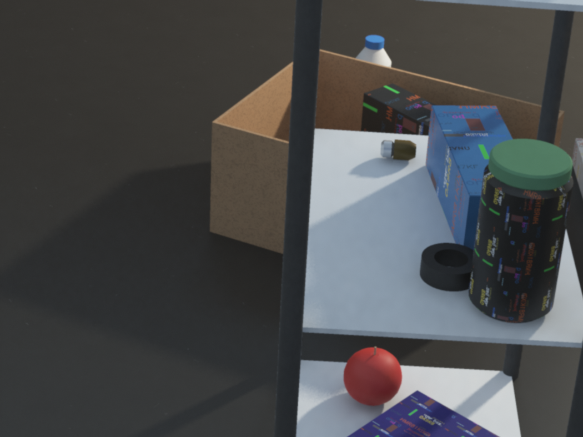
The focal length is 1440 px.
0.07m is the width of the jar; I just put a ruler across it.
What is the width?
0.07m
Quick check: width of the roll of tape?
0.04m
